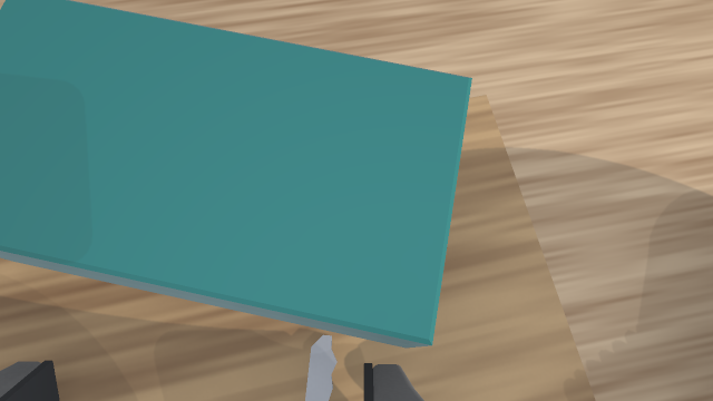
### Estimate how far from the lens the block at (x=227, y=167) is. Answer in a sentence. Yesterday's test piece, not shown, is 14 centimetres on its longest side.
Along the camera's viewing axis, the block at (x=227, y=167) is 8.8 centimetres out.

